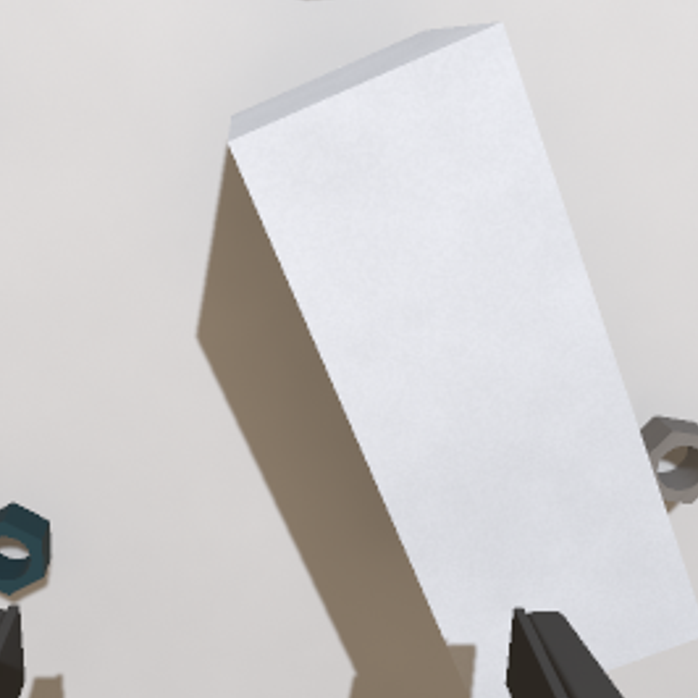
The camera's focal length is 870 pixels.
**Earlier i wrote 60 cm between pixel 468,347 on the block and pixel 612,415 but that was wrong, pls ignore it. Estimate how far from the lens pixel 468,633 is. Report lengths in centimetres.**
18.3 cm

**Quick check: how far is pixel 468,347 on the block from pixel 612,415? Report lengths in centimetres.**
3.1 cm

